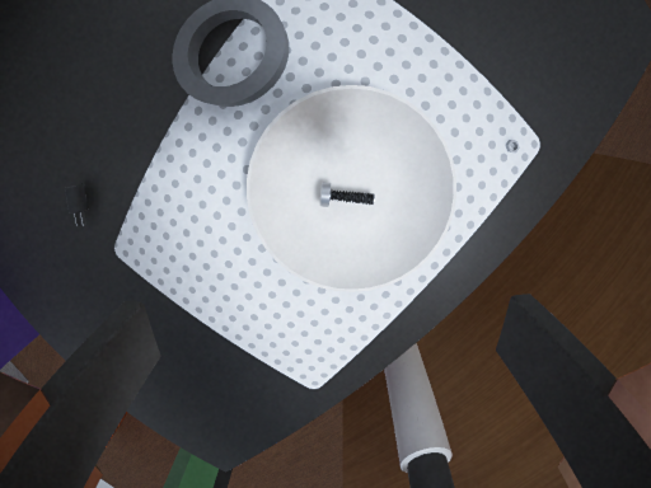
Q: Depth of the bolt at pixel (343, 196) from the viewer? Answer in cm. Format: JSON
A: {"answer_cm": 27.7}
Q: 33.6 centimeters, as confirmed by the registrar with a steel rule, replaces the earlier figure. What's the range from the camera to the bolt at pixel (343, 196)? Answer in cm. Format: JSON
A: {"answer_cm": 33.6}
